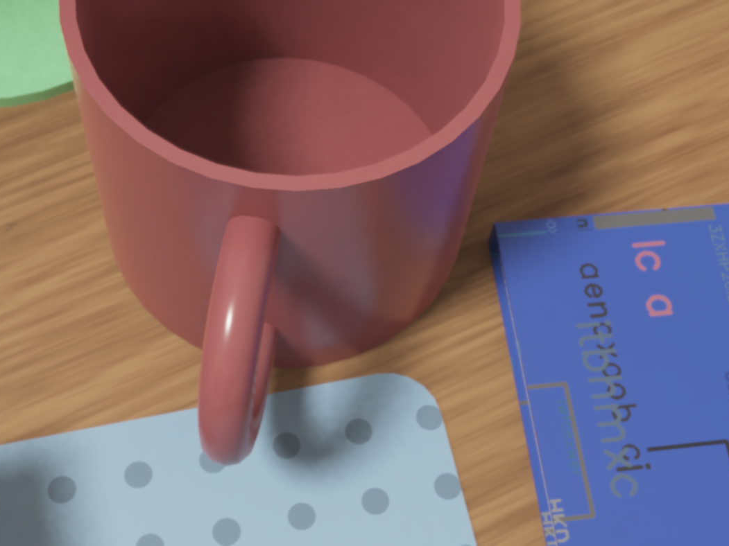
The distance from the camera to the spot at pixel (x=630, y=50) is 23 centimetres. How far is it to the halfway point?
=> 11.5 centimetres
